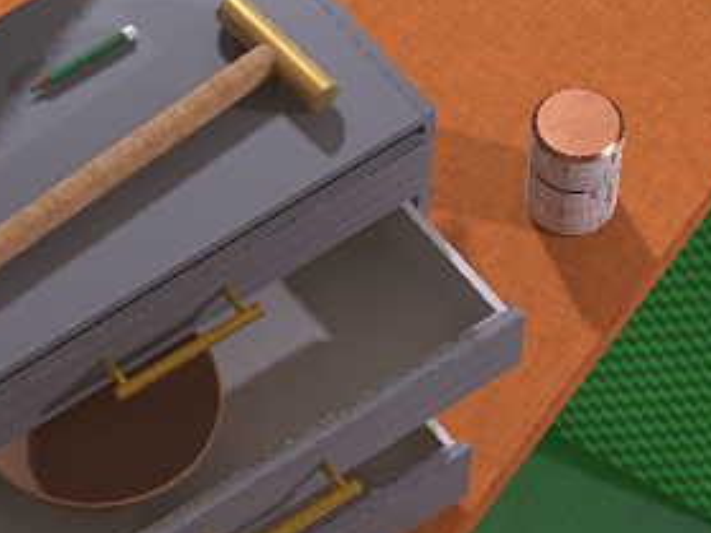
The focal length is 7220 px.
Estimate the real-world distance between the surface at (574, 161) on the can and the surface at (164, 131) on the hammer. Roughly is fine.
0.5 m
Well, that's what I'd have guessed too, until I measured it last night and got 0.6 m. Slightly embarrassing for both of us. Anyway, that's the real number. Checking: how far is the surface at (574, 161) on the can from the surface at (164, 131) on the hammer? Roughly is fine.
0.6 m
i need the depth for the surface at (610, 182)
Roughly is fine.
6.7 m
